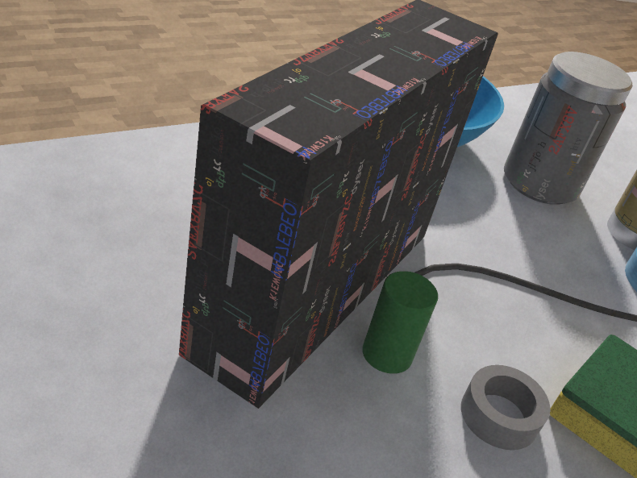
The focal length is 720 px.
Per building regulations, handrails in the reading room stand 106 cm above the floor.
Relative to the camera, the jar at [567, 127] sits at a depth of 58.2 cm.
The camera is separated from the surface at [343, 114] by 33.7 cm.
